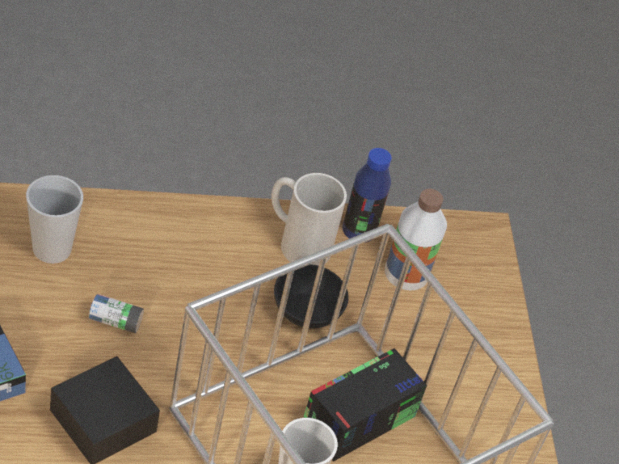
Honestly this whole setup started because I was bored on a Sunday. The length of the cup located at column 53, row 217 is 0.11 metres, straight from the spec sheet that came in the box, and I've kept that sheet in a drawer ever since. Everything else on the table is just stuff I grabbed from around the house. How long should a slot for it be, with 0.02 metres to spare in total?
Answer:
0.13 metres
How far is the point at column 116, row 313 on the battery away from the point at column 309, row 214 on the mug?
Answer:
0.27 metres
